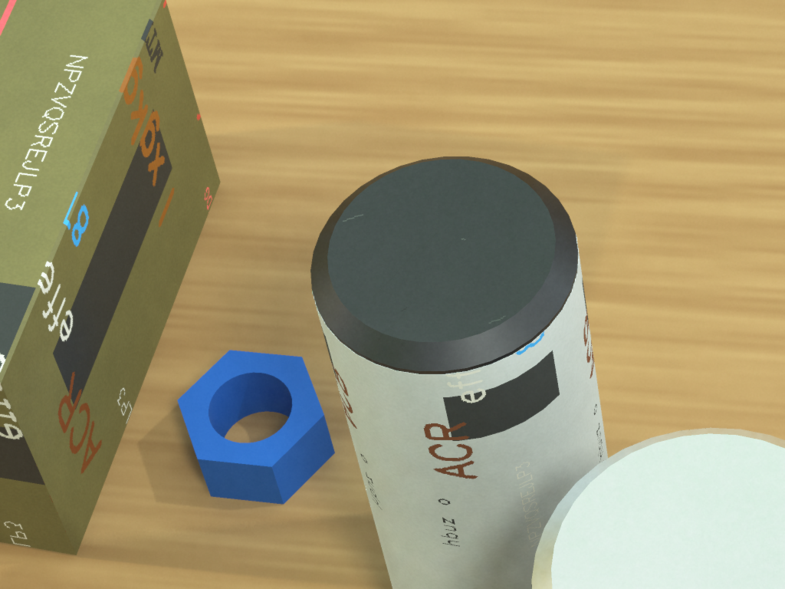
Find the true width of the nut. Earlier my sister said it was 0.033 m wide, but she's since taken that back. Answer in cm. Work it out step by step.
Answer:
Depth ≈ 67.2 cm
Endpoints: (194, 449), (319, 404)
Size in the image = √((319 − 194)² + (449 − 404)²) = 133 px
Focal length ≈ 2800 px
Real size = depth × size in the image / focal length = 67.2 × 133 / 2800 = 3.2 cm
